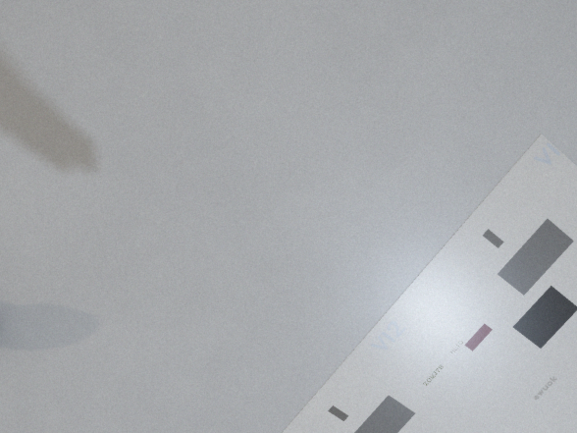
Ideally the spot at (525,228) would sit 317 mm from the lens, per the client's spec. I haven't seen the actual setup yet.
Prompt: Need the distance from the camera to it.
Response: Approximately 227 mm.

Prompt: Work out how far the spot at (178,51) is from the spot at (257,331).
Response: Approximately 115 mm.

